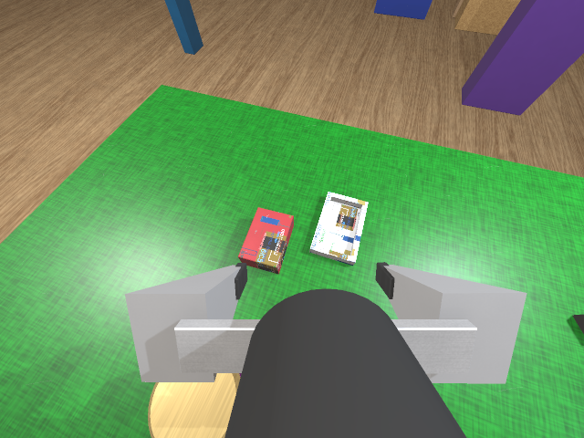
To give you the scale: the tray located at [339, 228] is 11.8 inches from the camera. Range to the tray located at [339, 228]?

11.8 inches

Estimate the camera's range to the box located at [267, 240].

10.3 inches

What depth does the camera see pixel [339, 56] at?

59.7 inches

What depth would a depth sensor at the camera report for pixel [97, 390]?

8.8 inches

